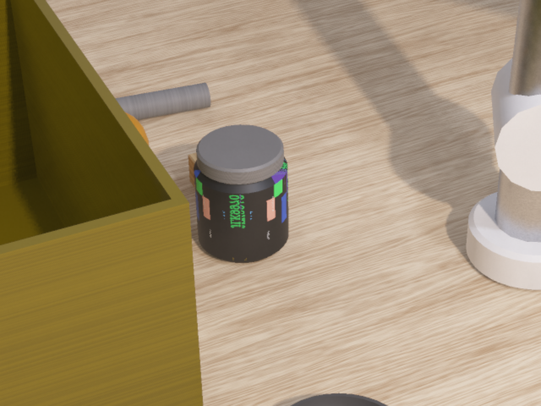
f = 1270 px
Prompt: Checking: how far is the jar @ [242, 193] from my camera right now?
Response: around 39.6 inches

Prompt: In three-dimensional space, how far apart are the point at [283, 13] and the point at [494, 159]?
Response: around 14.2 inches

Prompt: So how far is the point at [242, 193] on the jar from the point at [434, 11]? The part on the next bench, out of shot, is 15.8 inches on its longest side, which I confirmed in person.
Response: around 20 inches

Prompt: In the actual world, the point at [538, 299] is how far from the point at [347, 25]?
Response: around 19.4 inches

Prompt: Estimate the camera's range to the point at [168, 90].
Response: around 48.8 inches

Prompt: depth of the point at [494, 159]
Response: around 46.2 inches

